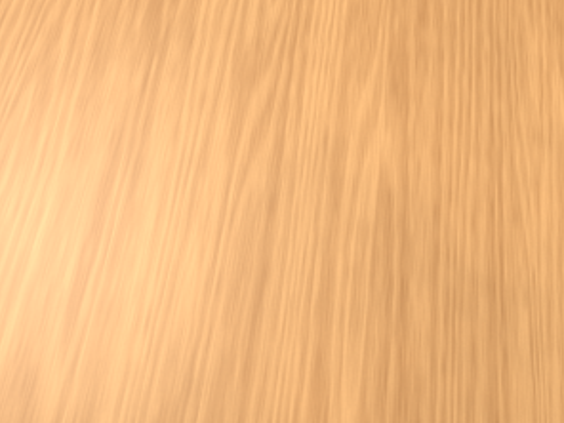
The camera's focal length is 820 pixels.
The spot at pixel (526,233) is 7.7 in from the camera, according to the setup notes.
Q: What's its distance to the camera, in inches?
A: 7.7
